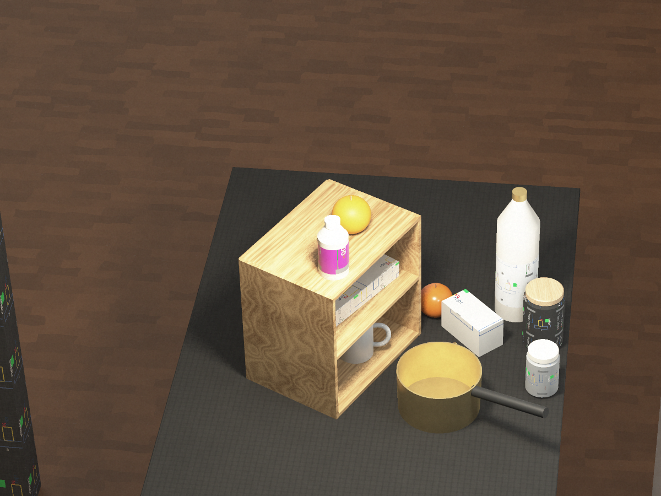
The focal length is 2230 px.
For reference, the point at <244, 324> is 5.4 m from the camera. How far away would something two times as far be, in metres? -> 10.8 m
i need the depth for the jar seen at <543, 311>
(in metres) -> 5.47 m
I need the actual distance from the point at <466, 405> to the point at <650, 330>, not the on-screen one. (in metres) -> 2.17 m
